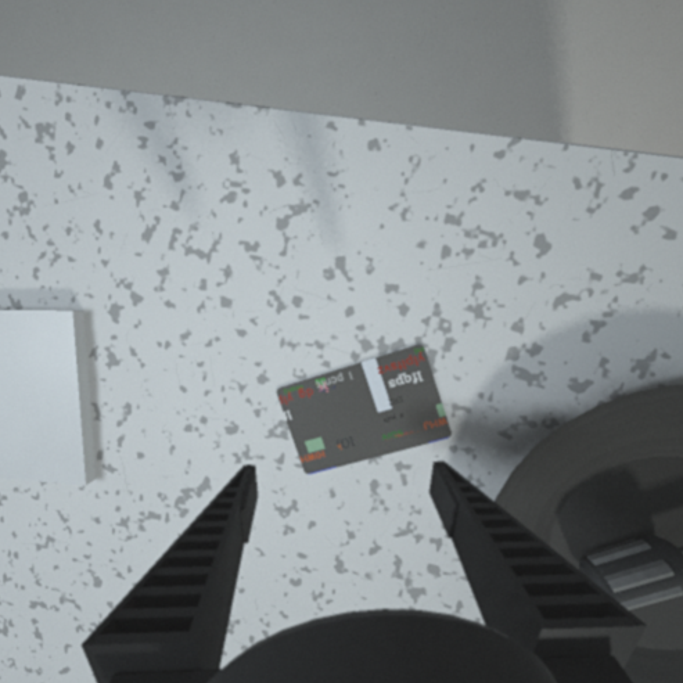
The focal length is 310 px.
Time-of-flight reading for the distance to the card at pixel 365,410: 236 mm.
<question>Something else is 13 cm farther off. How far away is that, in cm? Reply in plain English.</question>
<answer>It works out to 36.6 cm.</answer>
